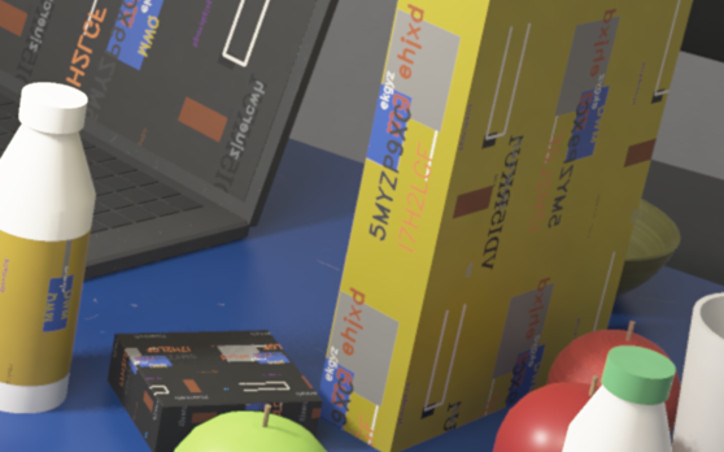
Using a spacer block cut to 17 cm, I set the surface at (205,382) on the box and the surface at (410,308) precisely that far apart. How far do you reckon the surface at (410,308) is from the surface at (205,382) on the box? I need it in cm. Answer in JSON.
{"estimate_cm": 17}
